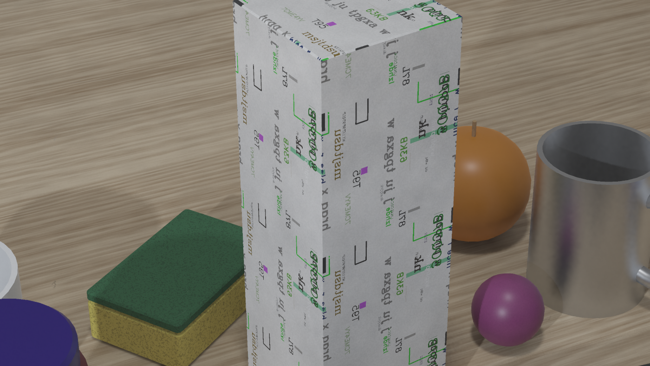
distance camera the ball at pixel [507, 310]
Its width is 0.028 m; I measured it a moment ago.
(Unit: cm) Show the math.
True span = 2.8 cm (as stated)
Edges: (471, 309), (544, 309)
Span in pixels = 544 − 471 = 73 px
Focal length ≈ 1440 px
Distance = focal length × true span / span in pixels = 1440 × 2.8 / 73 = 55.2 cm
